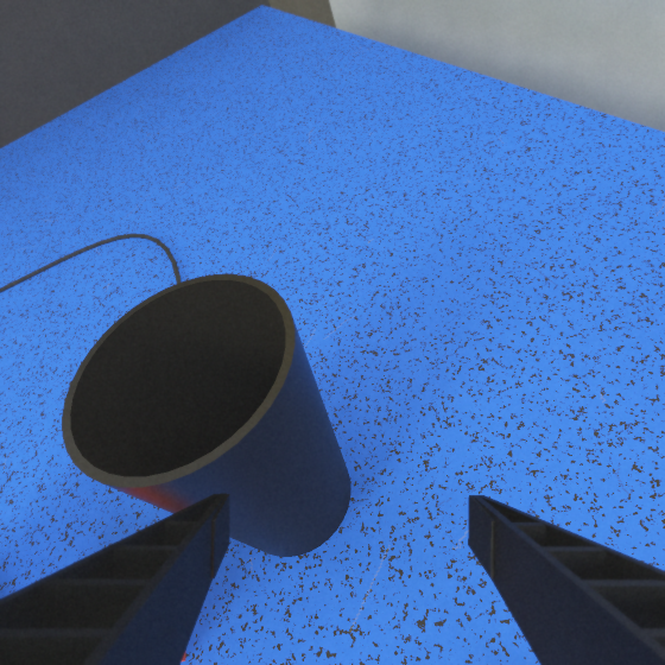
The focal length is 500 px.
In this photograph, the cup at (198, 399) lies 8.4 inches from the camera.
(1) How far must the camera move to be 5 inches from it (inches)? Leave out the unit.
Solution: 3.4
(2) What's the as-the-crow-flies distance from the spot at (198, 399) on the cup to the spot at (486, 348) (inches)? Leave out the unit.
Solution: 5.7
